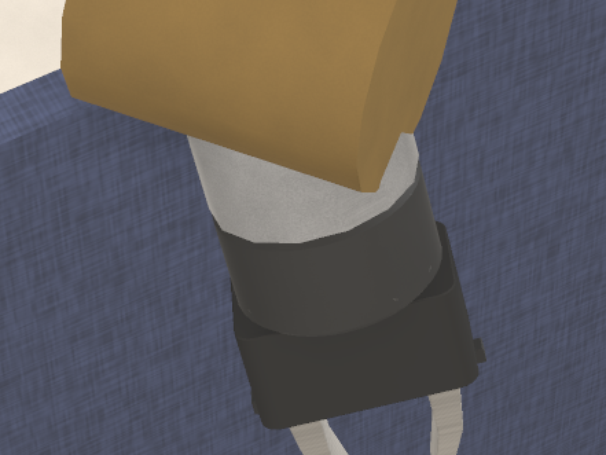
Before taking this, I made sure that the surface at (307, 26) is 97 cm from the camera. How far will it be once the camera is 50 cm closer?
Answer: 47 cm.
